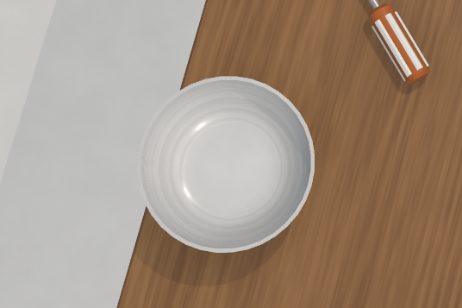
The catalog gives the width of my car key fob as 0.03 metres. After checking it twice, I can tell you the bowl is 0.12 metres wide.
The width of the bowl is 0.12 metres.
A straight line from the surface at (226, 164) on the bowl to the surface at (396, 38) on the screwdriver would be 0.15 metres long.
